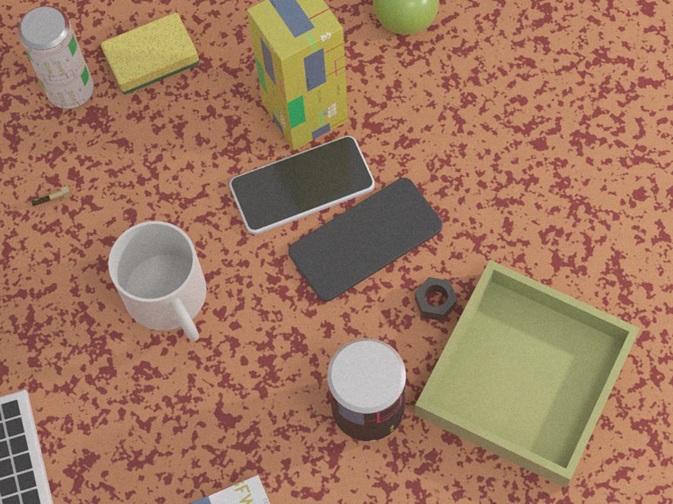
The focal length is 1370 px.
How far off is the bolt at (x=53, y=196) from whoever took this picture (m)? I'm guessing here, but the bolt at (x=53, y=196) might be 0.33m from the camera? 1.47
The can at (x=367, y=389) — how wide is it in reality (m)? 0.07
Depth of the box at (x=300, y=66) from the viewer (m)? 1.36
